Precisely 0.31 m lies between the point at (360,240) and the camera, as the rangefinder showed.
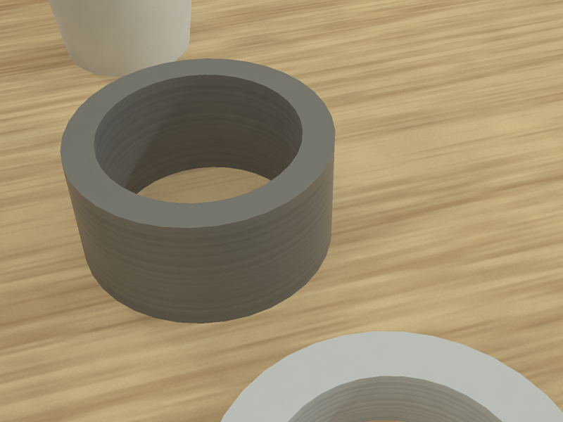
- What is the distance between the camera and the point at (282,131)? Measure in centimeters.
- The camera is 31.1 centimetres from the point at (282,131).
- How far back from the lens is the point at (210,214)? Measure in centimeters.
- Depth: 25.6 centimetres.
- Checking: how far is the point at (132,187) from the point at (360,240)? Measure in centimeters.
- It comes to 9.1 centimetres.
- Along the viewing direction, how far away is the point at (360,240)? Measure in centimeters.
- The answer is 31 centimetres.
